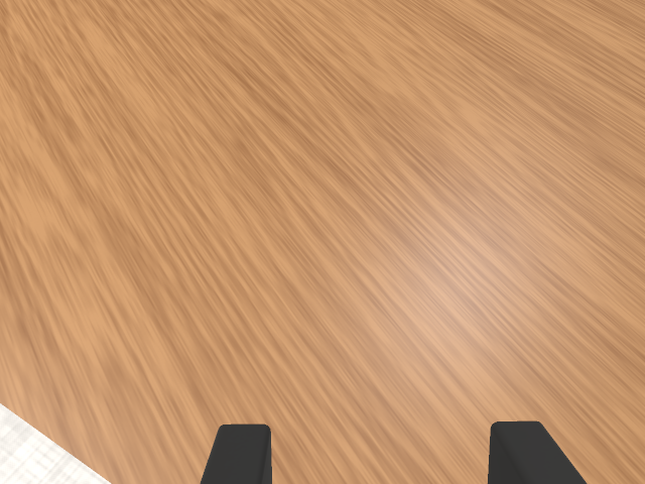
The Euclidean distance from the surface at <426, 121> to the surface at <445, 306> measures 10.5 centimetres.
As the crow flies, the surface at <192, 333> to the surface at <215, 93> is 13 centimetres.
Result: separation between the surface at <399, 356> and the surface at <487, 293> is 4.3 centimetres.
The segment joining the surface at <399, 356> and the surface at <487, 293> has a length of 4.3 centimetres.
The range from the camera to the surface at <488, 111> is 27.4 centimetres.
